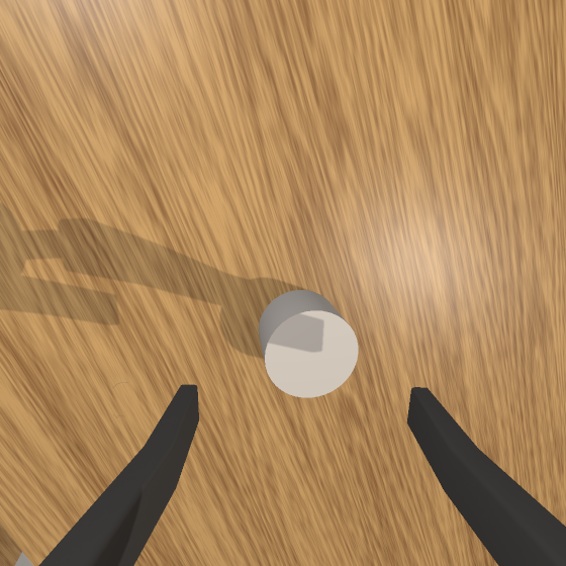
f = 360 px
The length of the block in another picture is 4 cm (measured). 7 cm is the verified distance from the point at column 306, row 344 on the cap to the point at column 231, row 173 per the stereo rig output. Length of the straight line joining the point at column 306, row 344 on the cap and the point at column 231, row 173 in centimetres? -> 7 cm
